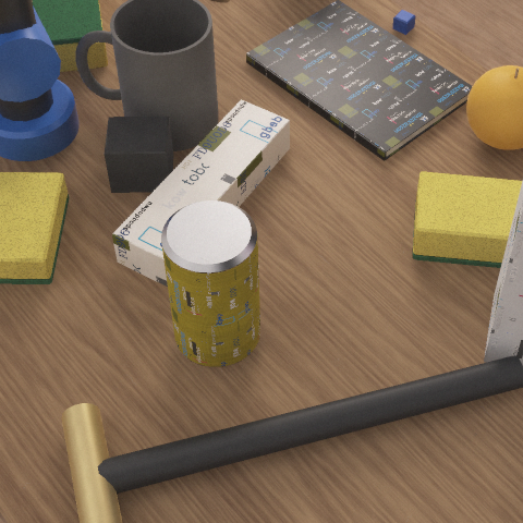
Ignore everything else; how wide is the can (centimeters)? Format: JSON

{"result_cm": 6}

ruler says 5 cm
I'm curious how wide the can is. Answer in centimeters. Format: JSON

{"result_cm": 5}

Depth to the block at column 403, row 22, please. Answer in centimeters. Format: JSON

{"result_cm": 83}

